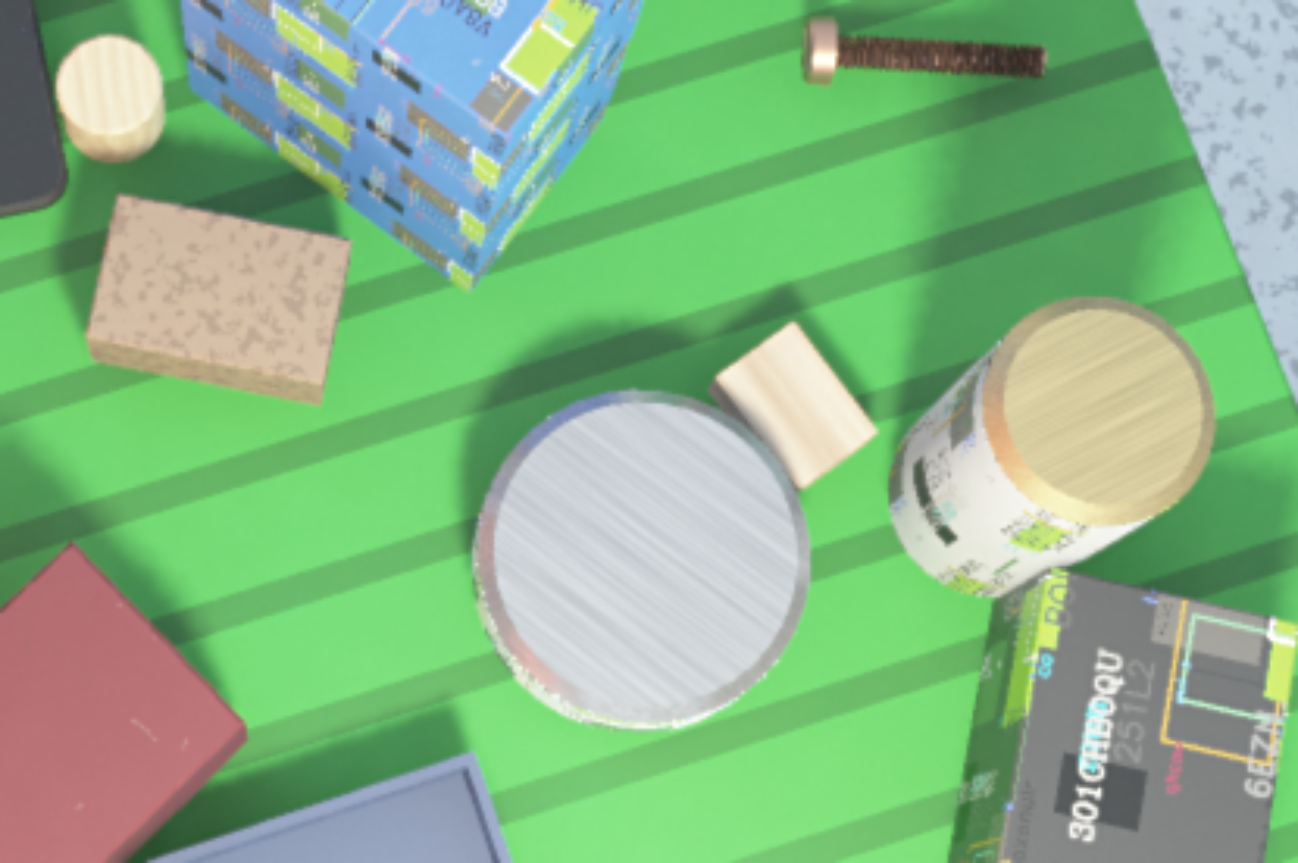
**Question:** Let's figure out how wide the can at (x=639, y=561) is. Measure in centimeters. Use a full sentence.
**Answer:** Width-wise, the can at (x=639, y=561) comes in at 8.5 centimeters.

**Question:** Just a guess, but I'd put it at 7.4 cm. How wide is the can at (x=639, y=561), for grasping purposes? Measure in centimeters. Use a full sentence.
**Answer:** The physical width of the can at (x=639, y=561) comes out to 8.5 centimeters.

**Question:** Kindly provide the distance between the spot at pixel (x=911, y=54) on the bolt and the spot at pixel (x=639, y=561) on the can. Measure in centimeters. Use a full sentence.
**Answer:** Measured in 3D, the distance from the spot at pixel (x=911, y=54) on the bolt to the spot at pixel (x=639, y=561) on the can is 16.2 centimeters.

